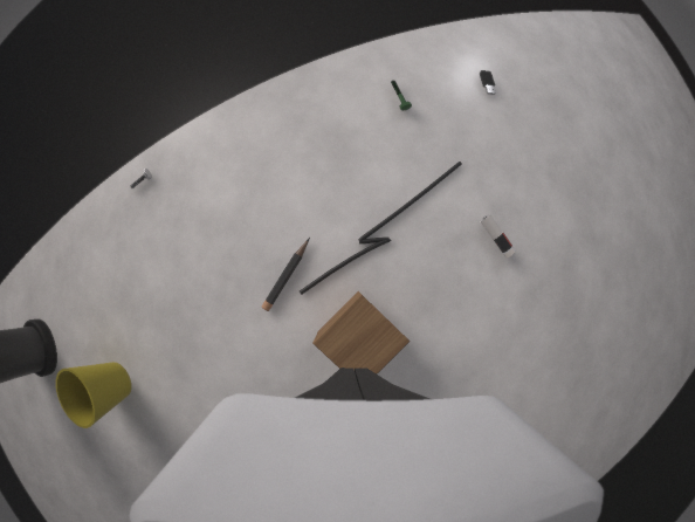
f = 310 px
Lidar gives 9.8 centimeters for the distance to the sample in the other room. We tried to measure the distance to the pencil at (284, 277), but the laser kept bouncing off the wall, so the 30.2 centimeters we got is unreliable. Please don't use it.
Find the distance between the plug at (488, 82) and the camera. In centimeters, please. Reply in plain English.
31.4 centimeters.
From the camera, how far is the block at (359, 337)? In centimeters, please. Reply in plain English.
That's 24.9 centimeters.
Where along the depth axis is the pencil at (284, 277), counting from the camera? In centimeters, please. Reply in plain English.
Estimated at 30 centimeters.
